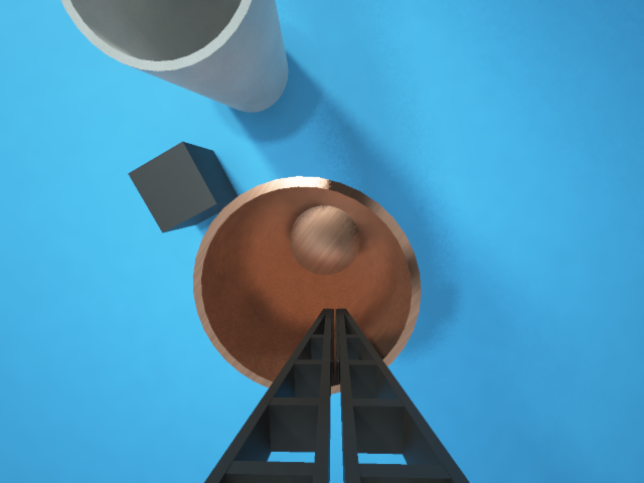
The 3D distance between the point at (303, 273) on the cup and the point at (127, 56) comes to 5.5 in.
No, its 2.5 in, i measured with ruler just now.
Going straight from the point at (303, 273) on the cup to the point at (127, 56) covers 2.5 in.
